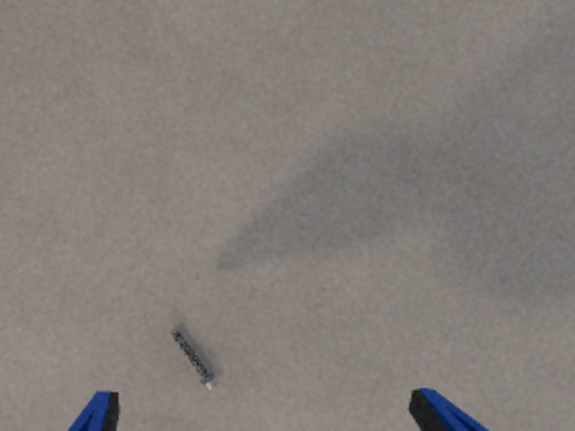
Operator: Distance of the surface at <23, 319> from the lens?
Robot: 149 mm
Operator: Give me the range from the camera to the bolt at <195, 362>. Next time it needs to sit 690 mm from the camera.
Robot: 163 mm
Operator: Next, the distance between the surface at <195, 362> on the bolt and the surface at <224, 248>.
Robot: 41 mm
